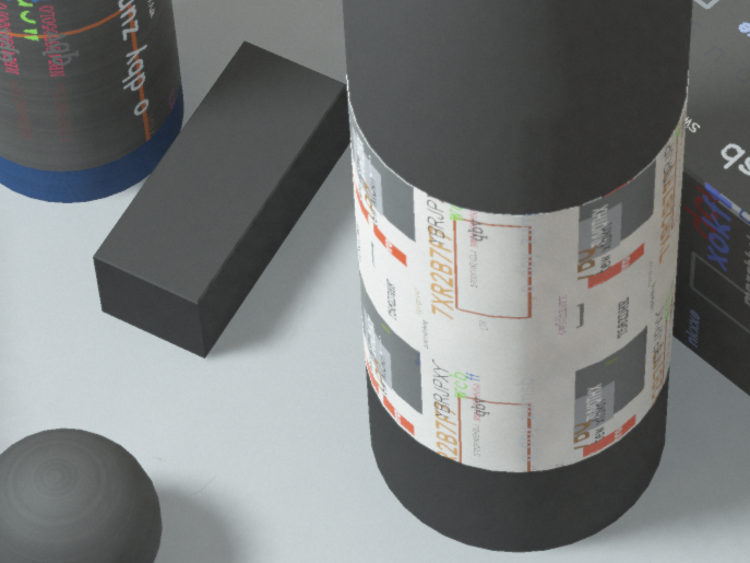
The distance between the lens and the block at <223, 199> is 982 millimeters.
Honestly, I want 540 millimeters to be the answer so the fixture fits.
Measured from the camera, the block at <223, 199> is 982 millimeters away.
